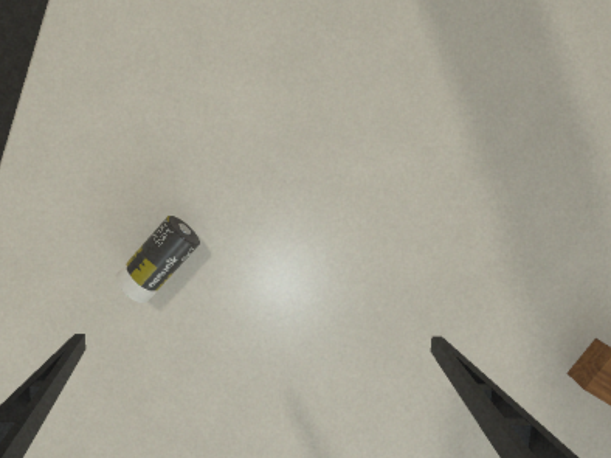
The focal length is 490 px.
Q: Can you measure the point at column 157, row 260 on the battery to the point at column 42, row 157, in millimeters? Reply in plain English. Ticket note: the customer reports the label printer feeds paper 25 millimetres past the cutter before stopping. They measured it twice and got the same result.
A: Around 99 millimetres.
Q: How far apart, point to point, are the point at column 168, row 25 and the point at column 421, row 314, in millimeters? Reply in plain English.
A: ~239 millimetres
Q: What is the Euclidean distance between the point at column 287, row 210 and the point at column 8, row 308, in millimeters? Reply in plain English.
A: Roughly 196 millimetres in a straight line.
